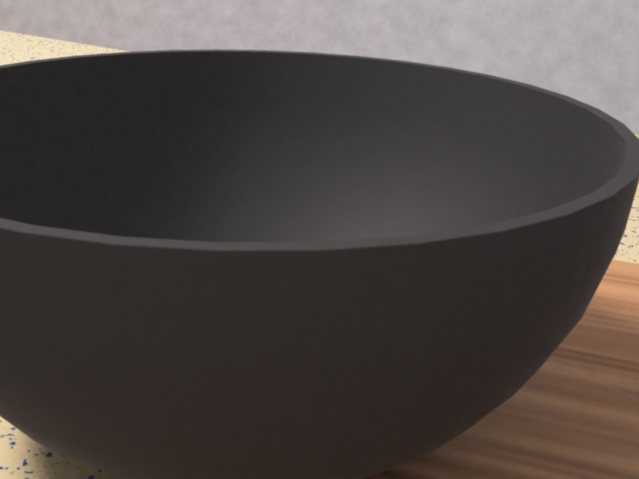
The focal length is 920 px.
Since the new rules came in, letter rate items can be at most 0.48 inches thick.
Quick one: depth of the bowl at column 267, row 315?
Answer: 4.9 inches
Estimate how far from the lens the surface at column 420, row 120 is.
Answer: 10 inches
